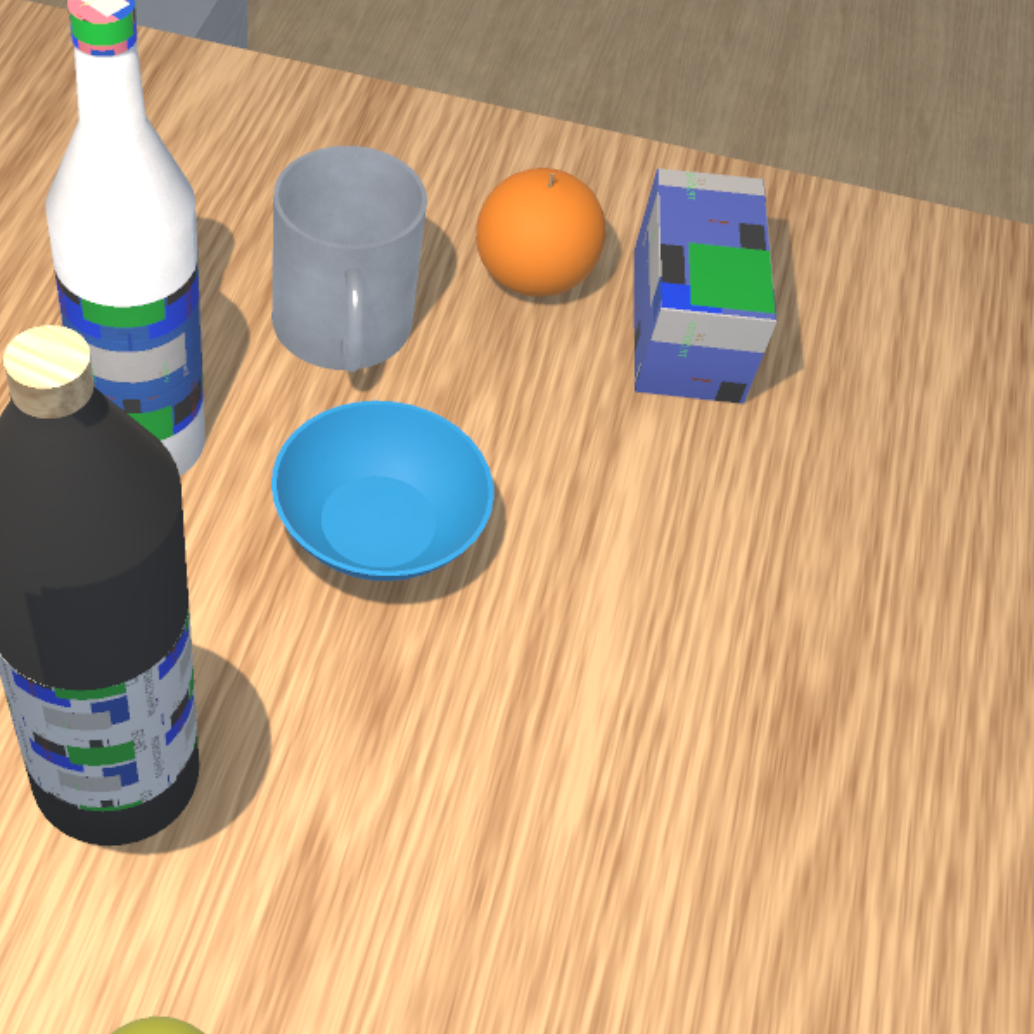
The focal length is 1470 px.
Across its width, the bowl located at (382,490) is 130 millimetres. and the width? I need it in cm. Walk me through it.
Real size = 13.0 cm (your figure)
So the width is 13.0 cm.
